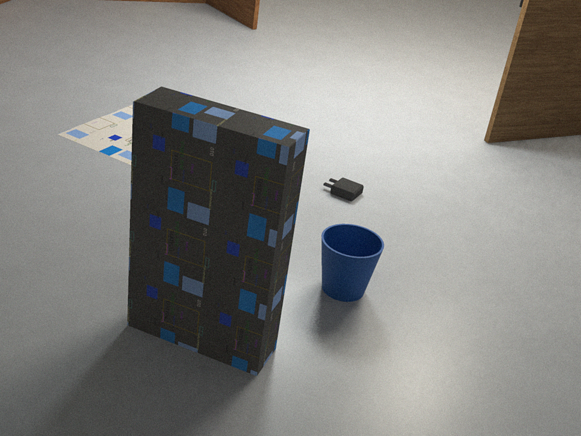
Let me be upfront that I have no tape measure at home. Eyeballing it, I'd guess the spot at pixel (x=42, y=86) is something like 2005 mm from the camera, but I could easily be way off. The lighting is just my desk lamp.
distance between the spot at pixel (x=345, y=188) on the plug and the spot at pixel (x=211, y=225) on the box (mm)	522
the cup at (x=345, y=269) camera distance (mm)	1013
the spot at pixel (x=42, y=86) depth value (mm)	1569
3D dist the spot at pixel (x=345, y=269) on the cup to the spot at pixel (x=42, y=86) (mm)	883
